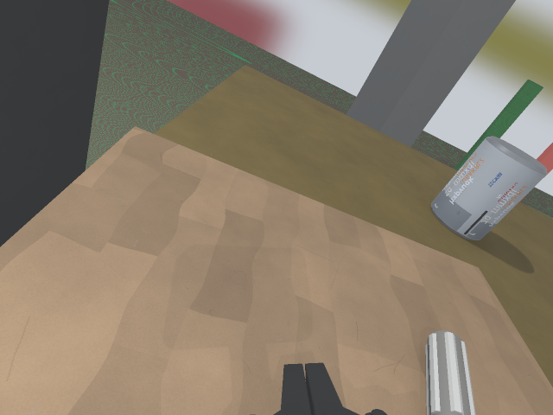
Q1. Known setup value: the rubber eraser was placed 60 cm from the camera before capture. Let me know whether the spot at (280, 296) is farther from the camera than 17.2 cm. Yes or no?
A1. yes

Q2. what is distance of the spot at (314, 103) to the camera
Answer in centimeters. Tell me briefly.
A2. About 62.7 cm.

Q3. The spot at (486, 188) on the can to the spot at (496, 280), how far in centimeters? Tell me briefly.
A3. approx 10.1 cm

